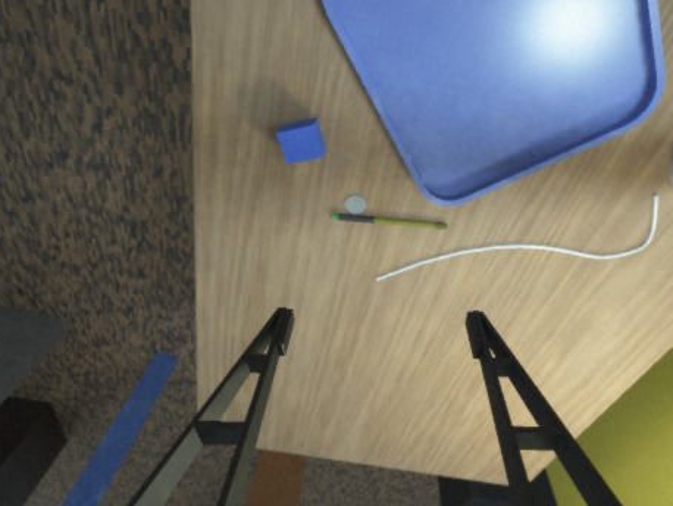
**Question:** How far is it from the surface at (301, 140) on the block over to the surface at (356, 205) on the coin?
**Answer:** They're about 10.1 cm apart.

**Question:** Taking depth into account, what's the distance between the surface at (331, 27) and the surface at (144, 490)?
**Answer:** They're about 35.9 cm apart.

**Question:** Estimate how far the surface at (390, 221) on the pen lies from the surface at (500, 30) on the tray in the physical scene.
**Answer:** Just about 21.8 cm.

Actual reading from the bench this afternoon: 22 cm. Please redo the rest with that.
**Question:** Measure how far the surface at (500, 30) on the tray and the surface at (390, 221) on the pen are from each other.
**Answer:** I get 22 cm.

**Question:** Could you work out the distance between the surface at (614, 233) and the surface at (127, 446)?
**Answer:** I get 182.6 cm.

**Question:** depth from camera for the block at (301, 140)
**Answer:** Depth: 38.2 cm.

